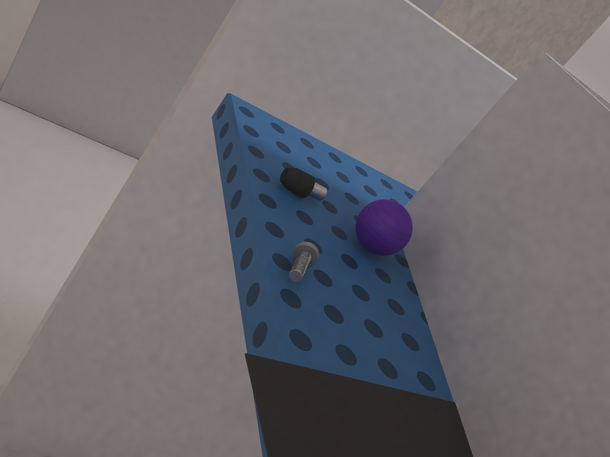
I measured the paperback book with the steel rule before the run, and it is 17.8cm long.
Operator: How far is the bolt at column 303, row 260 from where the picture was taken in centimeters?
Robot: The bolt at column 303, row 260 sits about 36.7 cm away.
